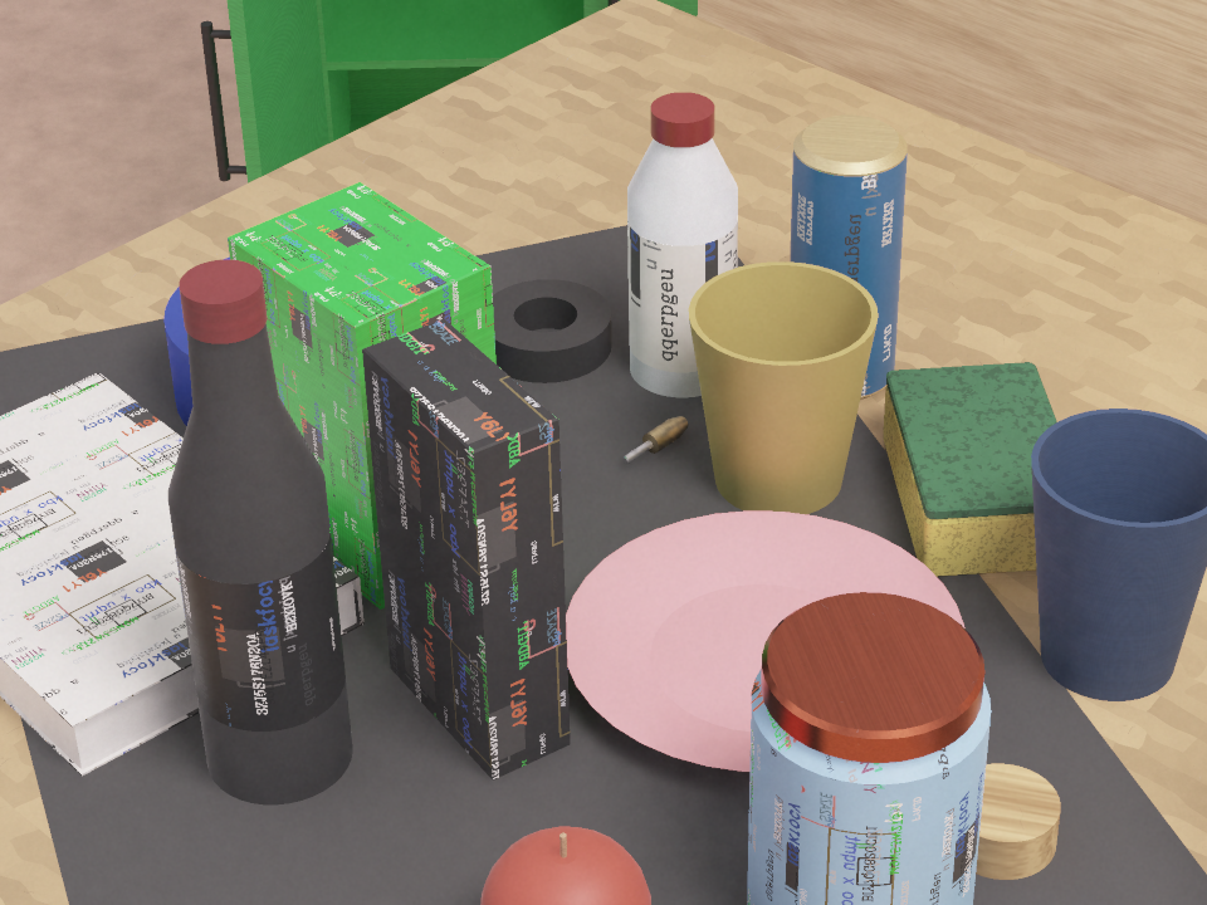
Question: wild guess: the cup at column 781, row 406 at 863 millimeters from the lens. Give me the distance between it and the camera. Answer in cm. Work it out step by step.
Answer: True span ≈ 7.2 cm
Endpoints: (699, 383), (861, 390)
Span in pixels = √((861 − 699)² + (390 − 383)²) = 162 px
Focal length ≈ 2580 px
Depth = focal length × true span ÷ span in pixels = 2580 × 7.2 ÷ 162 = 114.7 cm
